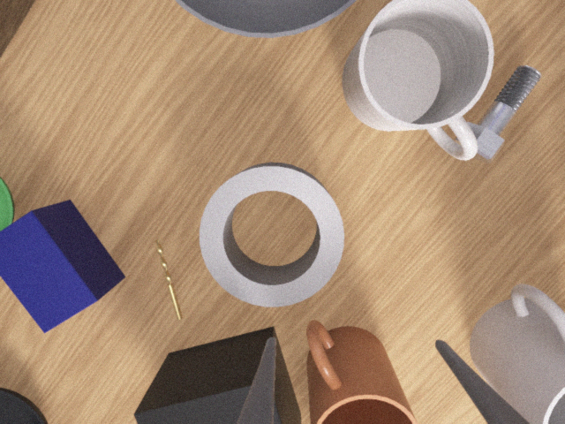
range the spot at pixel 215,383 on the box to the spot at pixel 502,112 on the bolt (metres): 0.306
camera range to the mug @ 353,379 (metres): 0.294
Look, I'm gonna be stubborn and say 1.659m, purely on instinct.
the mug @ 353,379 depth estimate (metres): 0.294
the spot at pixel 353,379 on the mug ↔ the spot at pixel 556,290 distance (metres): 0.215
